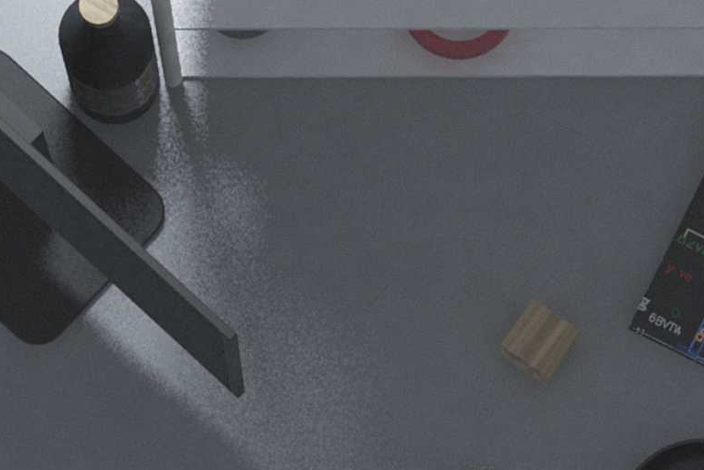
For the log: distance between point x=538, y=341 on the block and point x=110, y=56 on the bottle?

approx 0.44 m

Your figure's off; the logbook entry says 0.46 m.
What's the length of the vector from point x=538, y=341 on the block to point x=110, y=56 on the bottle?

I get 0.46 m.

